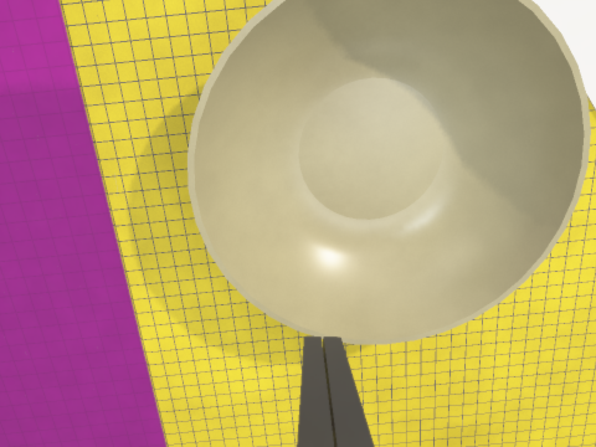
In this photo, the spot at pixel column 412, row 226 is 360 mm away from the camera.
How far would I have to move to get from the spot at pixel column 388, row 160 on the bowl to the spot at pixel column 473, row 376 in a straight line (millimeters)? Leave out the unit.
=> 197
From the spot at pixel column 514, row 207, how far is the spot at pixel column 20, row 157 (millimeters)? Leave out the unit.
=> 1397
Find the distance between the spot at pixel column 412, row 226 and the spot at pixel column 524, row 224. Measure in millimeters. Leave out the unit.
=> 69
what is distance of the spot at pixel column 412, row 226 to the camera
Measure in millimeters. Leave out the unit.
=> 360
